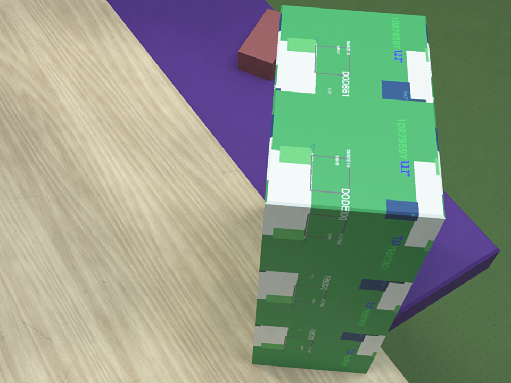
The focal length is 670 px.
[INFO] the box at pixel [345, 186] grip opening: 0.06 m
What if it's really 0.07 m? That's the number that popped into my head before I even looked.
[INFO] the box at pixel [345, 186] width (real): 0.06 m
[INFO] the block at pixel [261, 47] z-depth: 0.48 m
